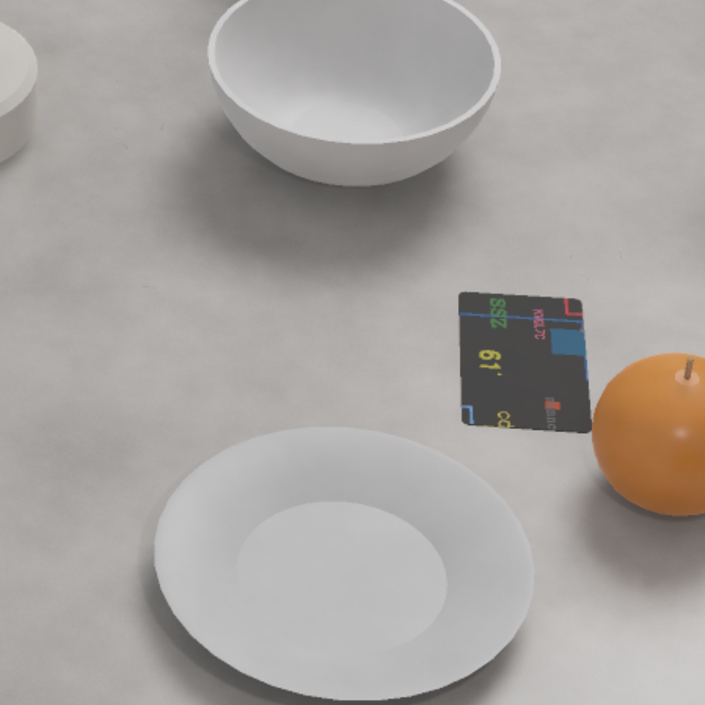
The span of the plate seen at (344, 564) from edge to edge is 147 mm.
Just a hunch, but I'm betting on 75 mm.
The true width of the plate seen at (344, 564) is 147 mm.
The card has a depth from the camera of 1200 mm.
